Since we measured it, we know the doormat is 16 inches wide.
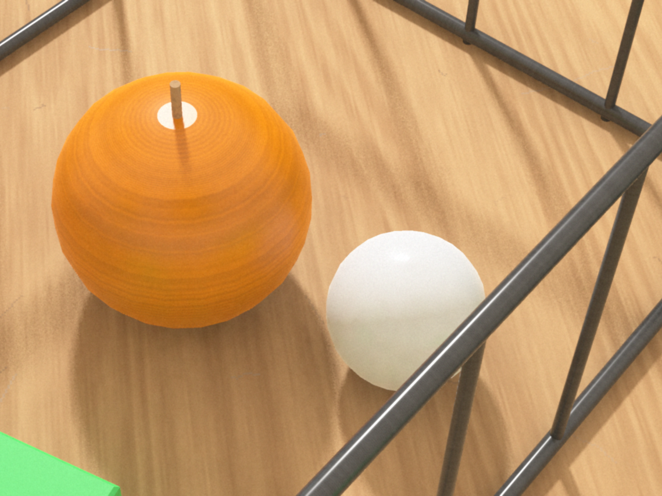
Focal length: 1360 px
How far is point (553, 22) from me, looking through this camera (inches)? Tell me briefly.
Approximately 17.3 inches.
